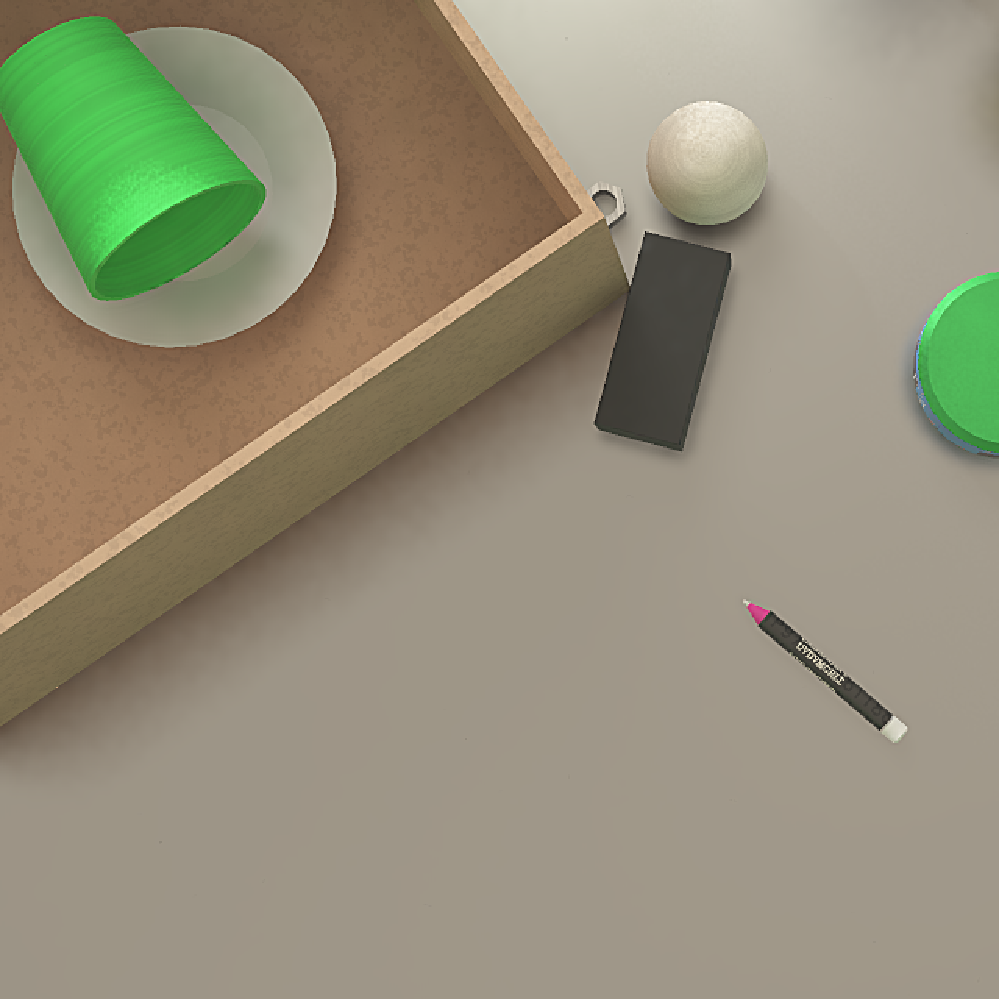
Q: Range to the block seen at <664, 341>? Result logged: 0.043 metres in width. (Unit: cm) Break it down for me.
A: Actual size ≈ 4.3 cm (your figure)
Edge pixels: (618, 329), (707, 352)
Size in the image = √((707 − 618)² + (352 − 329)²) = 92 px
Focal length ≈ 1970 px
Depth = focal length × actual size / size in the image = 1970 × 4.3 / 92 = 92.1 cm
